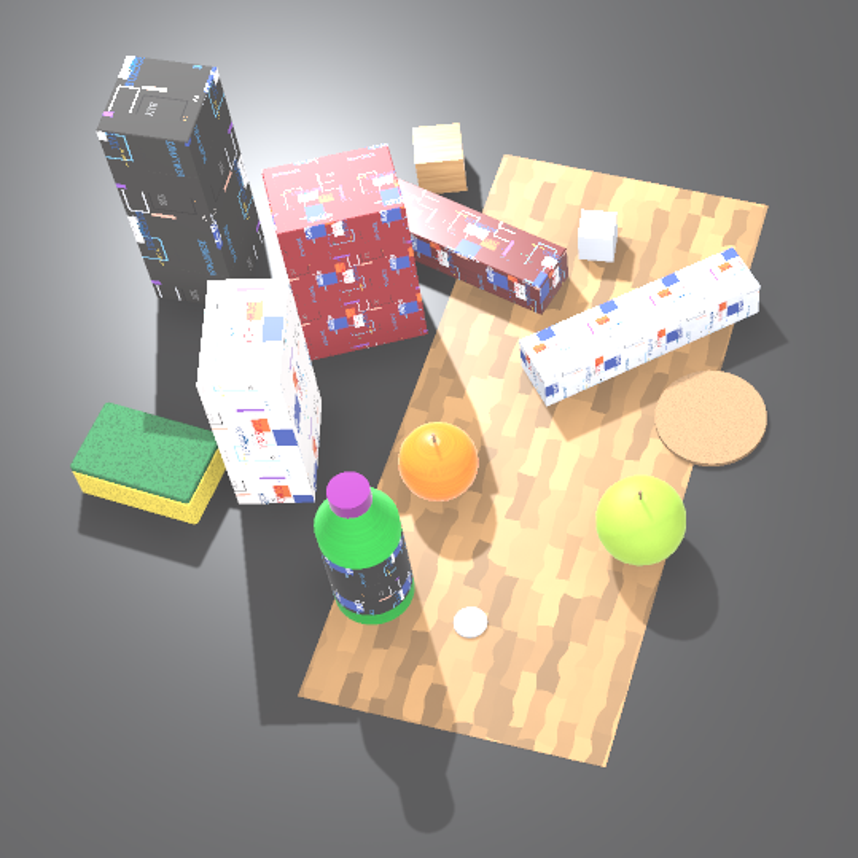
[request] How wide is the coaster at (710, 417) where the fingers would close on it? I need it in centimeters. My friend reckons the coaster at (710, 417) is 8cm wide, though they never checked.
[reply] Approx. 9cm.
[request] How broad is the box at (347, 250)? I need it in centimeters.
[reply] Approx. 9cm.
